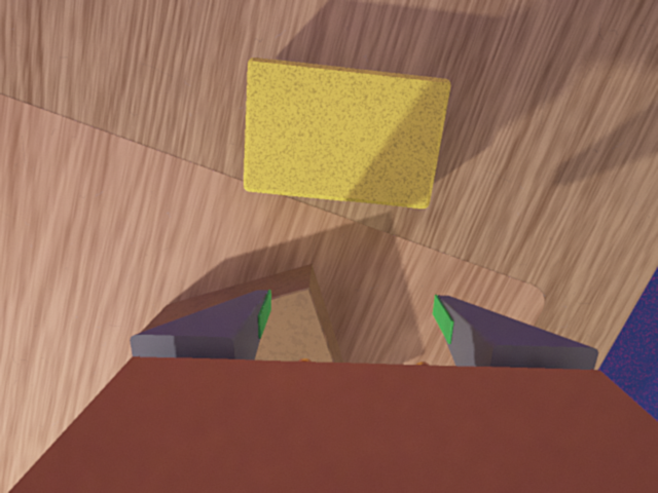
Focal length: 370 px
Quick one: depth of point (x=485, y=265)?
roughly 22.9 centimetres
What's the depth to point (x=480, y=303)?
roughly 23.5 centimetres
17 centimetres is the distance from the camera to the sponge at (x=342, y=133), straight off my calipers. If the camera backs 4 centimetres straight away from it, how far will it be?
21 centimetres
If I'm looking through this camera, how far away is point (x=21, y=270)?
roughly 22.2 centimetres
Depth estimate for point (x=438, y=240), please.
roughly 22 centimetres
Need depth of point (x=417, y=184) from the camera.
roughly 17.7 centimetres
